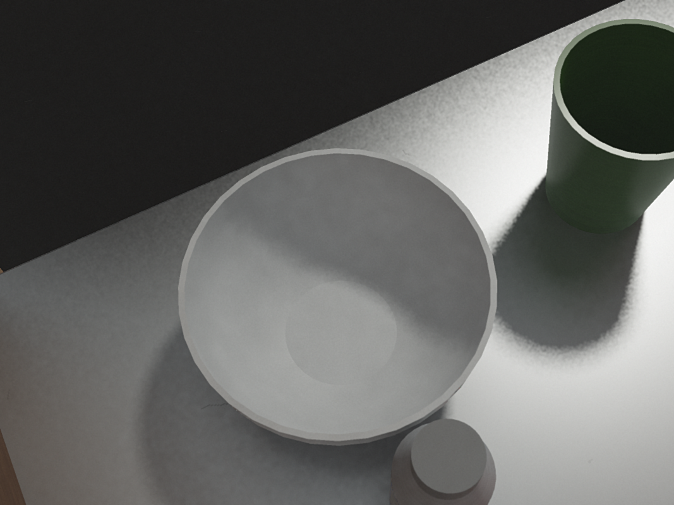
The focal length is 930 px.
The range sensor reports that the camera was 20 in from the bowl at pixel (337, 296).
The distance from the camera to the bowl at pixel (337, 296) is 20 in.
